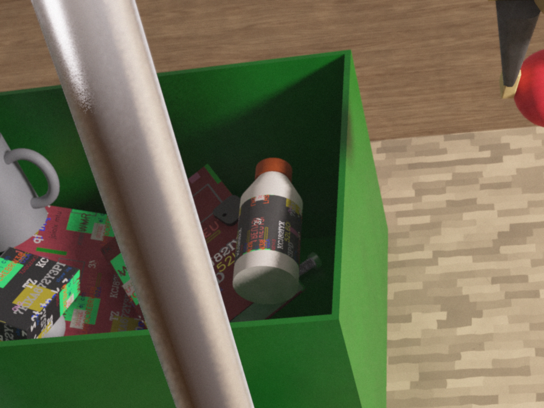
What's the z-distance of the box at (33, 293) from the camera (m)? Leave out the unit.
1.05
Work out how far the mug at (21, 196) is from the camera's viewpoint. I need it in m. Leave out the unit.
1.147
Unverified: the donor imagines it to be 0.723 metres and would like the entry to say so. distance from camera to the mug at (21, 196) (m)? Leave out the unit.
1.147
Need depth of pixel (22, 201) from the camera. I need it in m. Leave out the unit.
1.148
